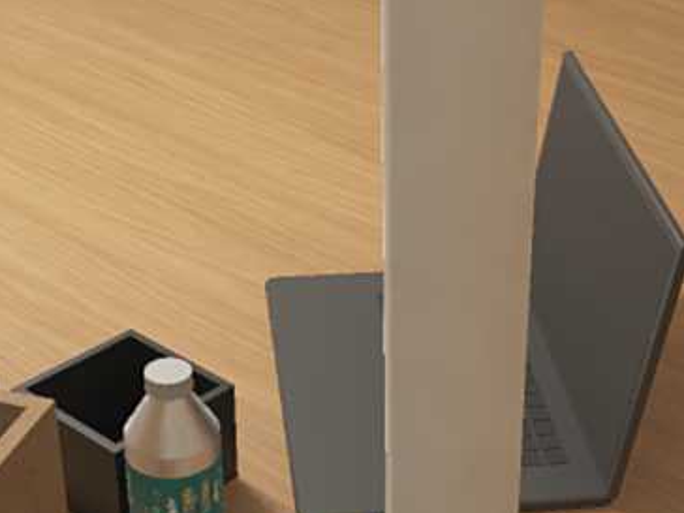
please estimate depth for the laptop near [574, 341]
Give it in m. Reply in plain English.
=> The laptop near [574, 341] sits about 1.24 m away.
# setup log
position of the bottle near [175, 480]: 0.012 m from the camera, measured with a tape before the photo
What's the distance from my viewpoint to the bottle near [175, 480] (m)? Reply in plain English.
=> Roughly 1.02 m. The 0.012 m figure must have the wrong number or unit.
